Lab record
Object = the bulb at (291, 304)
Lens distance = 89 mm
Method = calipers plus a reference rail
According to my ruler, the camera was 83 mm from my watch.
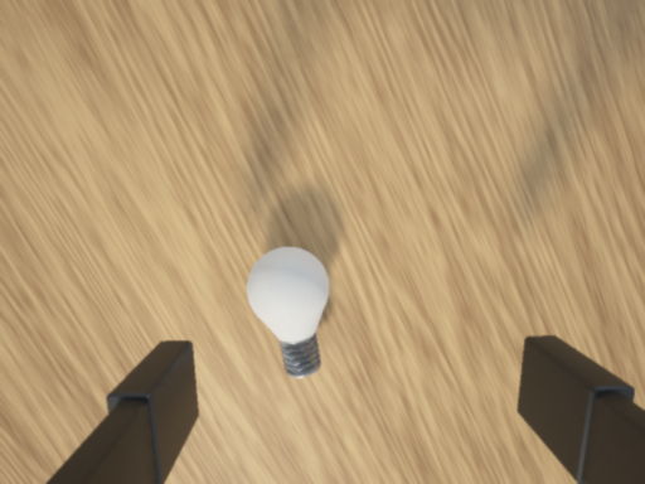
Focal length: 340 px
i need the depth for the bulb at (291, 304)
89 mm
